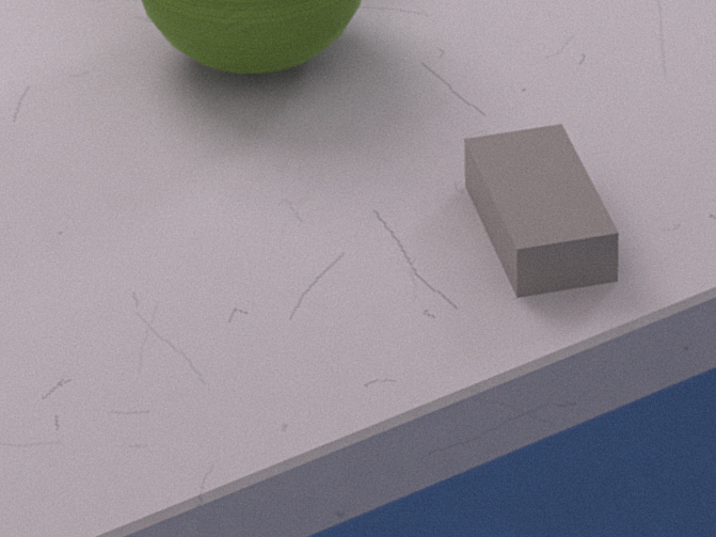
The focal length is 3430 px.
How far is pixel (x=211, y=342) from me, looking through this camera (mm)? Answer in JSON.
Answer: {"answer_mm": 990}
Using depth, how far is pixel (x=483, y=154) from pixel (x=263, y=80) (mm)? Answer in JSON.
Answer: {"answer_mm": 101}
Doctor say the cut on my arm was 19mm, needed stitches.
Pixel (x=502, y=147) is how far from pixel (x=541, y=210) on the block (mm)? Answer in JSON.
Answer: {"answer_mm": 36}
